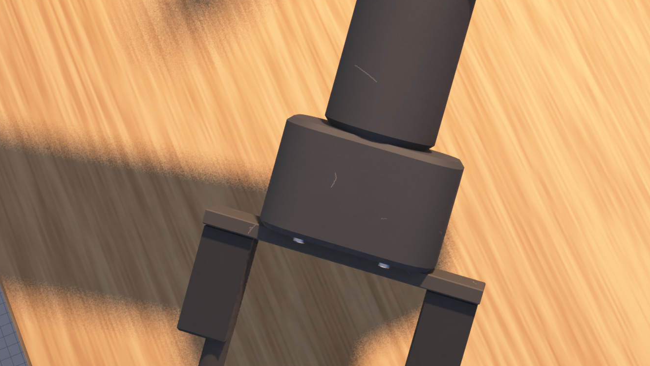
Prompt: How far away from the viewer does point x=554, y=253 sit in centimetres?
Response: 78.1 centimeters from the camera.

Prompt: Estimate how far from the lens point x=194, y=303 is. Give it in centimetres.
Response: About 65.9 centimeters.

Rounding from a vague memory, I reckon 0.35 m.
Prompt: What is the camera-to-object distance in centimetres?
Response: Somewhere near 65.9 centimeters.

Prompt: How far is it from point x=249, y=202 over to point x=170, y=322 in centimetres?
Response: Around 6.8 centimeters, point to point.

